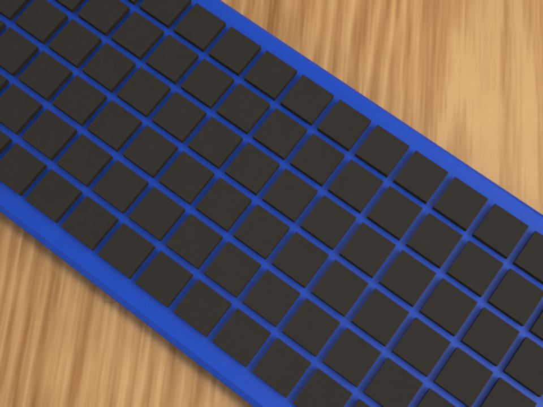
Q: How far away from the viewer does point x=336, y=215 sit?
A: 319 millimeters
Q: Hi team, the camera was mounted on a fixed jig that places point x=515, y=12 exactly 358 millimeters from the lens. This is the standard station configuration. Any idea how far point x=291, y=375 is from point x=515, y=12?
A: 191 millimeters
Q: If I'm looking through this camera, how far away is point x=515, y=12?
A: 358 millimeters
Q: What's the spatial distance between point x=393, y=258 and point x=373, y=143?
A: 47 millimeters
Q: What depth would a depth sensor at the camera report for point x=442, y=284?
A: 305 millimeters
